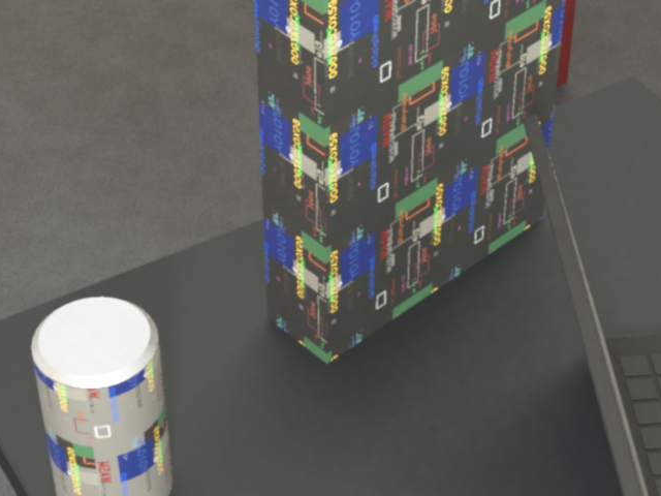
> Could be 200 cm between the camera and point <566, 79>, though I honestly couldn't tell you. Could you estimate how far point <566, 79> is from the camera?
Around 277.2 cm
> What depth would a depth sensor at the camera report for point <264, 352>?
Around 107 cm
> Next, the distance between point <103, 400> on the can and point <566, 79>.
Around 197 cm
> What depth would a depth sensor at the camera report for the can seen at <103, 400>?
Around 89.6 cm
